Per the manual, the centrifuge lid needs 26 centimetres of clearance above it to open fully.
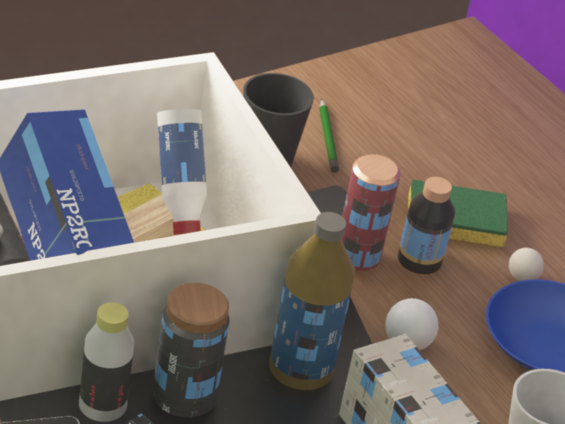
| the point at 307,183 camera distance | 216 centimetres. |
